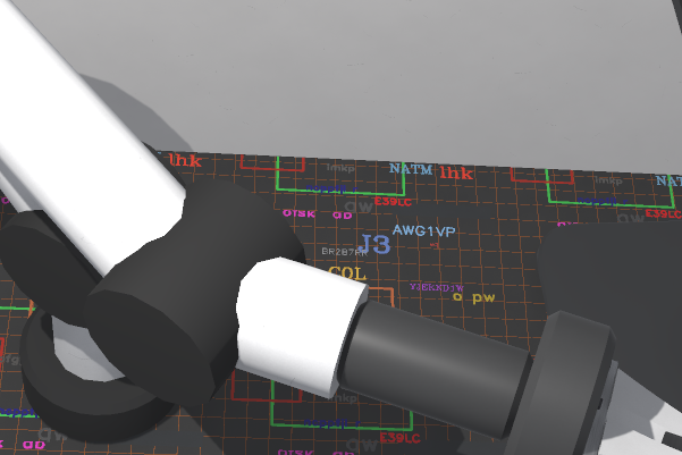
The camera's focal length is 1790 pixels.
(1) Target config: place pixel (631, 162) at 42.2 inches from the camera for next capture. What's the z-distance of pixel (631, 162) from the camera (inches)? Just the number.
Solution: 53.1
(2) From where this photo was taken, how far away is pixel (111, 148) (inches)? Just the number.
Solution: 30.5
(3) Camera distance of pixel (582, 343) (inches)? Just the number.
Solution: 28.8
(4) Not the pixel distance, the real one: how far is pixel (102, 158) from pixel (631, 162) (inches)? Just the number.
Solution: 26
